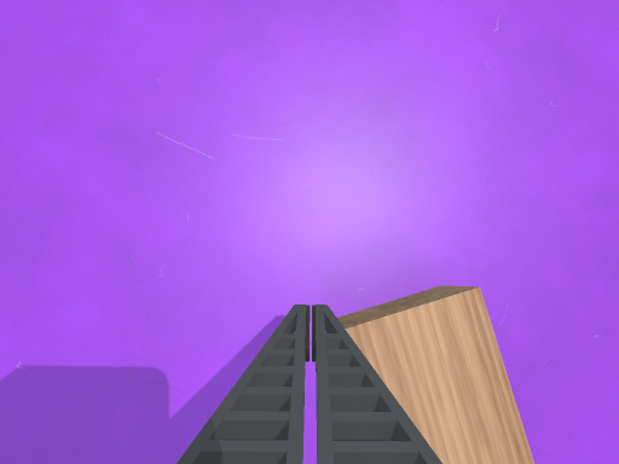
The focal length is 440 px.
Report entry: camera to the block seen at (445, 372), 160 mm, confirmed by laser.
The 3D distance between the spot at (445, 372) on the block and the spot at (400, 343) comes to 20 mm.
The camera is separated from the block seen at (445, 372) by 160 mm.
